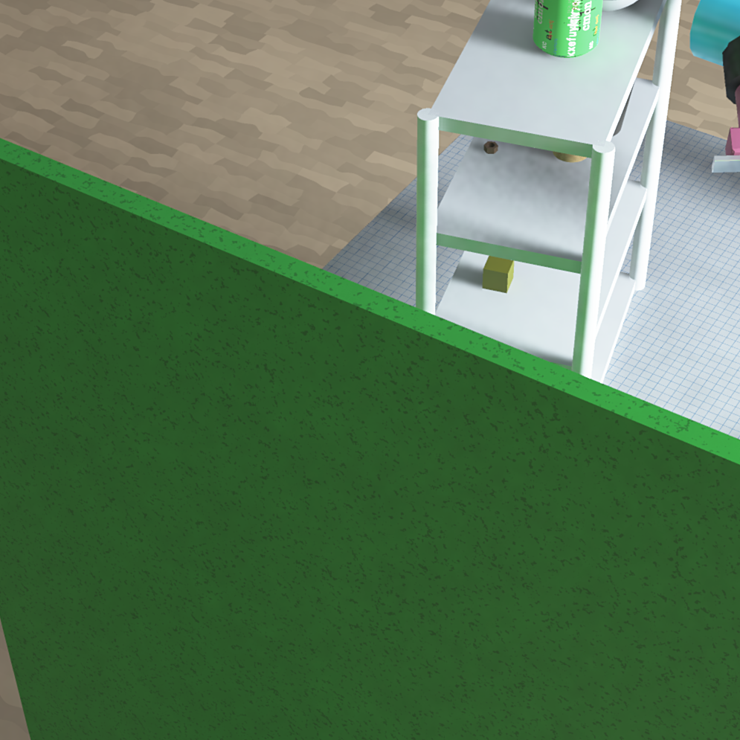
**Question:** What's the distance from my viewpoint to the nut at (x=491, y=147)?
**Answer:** roughly 1.8 m

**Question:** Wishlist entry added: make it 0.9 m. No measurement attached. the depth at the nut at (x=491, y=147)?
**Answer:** roughly 1.8 m

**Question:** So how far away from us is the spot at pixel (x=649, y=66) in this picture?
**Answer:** roughly 3.8 m

